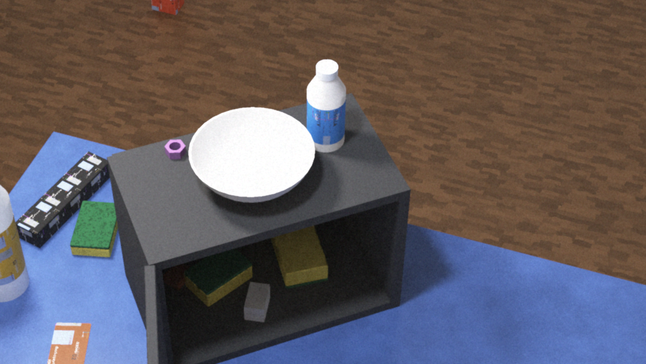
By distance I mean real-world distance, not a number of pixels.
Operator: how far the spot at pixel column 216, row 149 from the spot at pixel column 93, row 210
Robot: That's roughly 36 cm.
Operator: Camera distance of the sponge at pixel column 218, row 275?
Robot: I'd say 188 cm.
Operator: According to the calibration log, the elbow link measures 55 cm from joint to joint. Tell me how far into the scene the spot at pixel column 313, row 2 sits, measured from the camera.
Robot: The spot at pixel column 313, row 2 sits about 387 cm away.
